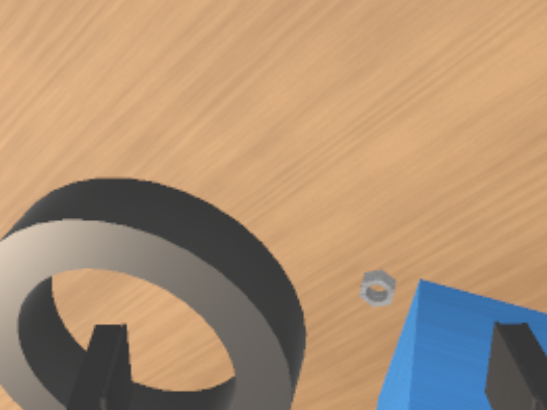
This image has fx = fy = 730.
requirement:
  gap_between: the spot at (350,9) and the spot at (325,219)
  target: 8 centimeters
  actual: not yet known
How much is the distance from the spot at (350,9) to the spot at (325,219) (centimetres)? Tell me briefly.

Somewhere around 6 centimeters.

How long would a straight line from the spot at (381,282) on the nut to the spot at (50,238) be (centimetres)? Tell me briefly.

Around 10 centimeters, point to point.

